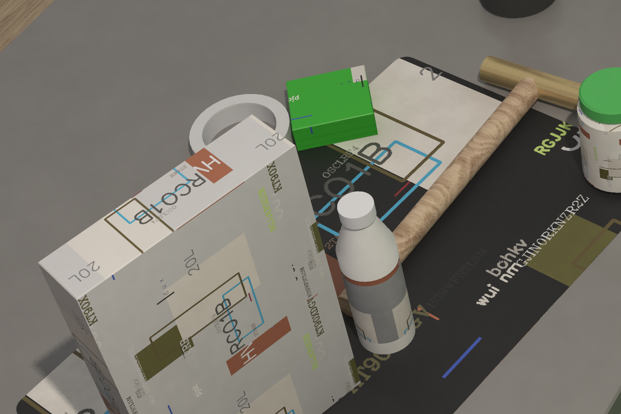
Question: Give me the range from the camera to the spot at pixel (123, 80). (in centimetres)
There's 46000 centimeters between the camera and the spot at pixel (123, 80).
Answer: I think there's been a mix-up: it looks like 165 centimeters, not 46000 centimeters.

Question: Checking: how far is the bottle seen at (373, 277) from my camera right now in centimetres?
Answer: 124.6 centimeters

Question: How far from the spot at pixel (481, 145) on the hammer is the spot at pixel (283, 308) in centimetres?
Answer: 34.1 centimeters

